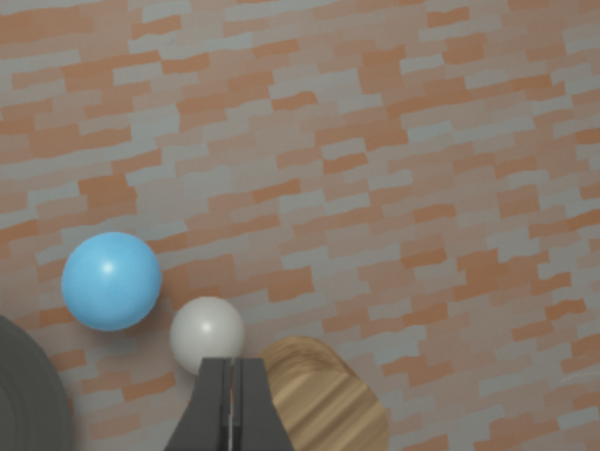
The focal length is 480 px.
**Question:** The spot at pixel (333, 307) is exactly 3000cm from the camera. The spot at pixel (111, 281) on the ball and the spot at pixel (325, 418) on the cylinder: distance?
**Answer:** Around 11.4cm

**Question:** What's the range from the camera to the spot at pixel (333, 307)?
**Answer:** About 28.8cm, going by the photo. Is 3000cm a typo?

